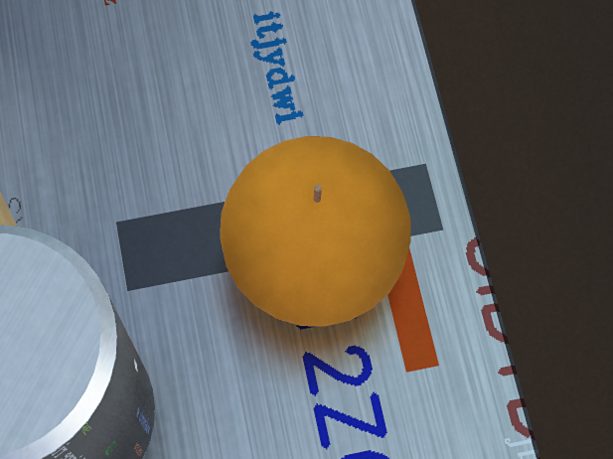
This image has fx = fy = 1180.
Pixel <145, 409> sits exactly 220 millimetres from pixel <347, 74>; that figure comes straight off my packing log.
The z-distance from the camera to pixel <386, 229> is 536 millimetres.
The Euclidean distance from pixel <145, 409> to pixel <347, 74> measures 220 millimetres.
